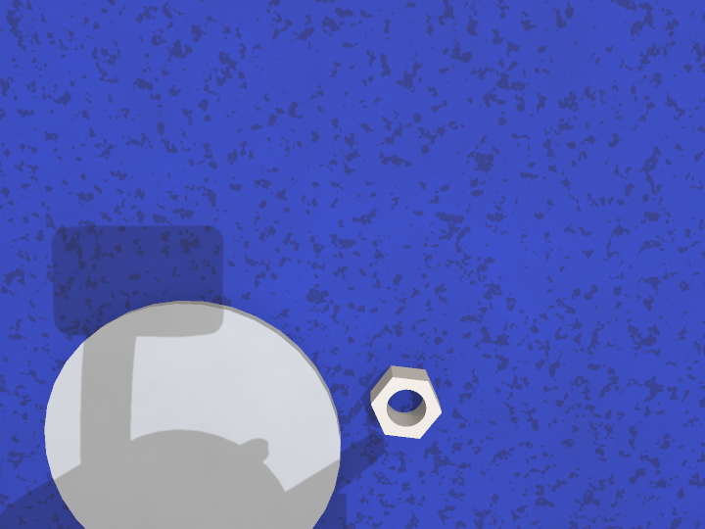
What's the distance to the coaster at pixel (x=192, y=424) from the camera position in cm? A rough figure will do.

20

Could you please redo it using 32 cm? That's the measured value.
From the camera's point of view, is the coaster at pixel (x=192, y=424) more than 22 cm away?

yes

